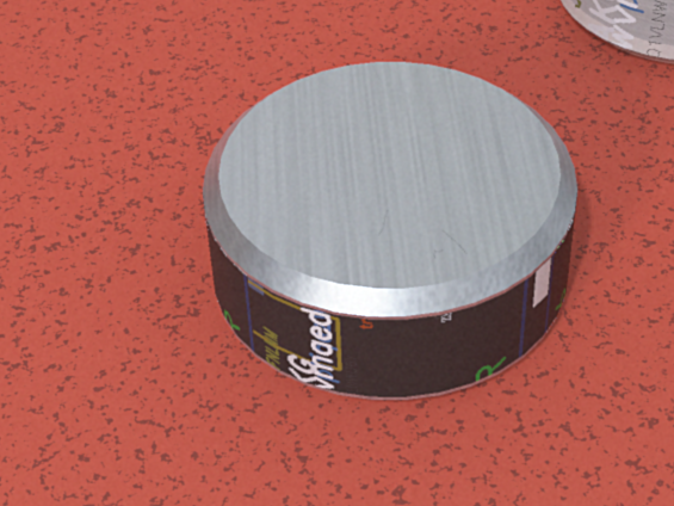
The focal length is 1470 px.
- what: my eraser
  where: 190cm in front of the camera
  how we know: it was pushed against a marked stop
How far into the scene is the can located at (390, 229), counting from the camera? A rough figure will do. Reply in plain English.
32cm from the camera.
